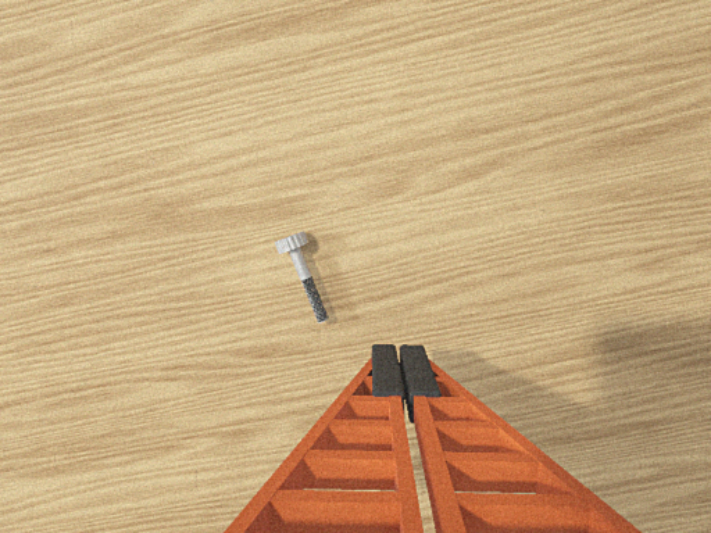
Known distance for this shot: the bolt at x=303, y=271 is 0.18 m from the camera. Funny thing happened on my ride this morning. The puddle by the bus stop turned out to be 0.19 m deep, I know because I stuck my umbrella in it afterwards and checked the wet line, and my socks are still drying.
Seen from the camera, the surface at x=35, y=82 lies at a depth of 0.18 m.
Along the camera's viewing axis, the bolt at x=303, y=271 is 0.18 m out.
